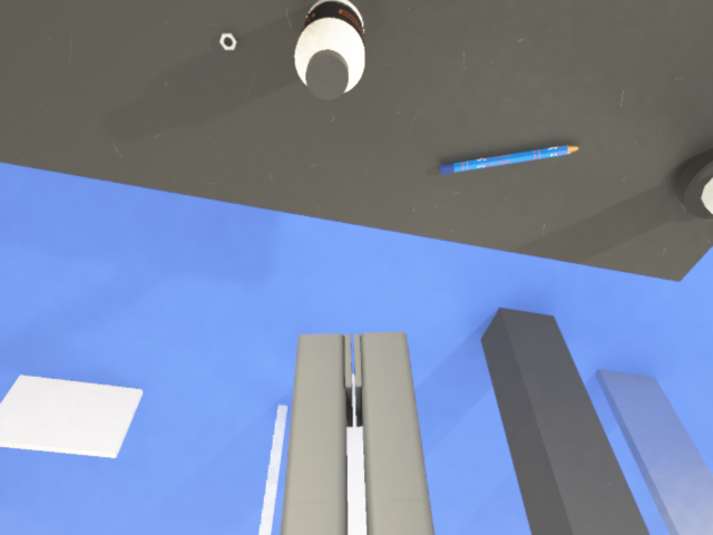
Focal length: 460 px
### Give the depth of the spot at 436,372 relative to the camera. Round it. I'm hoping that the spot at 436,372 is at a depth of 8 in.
77 in.

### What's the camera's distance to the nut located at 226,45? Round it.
16 in.

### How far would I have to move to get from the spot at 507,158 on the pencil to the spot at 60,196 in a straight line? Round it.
55 in.

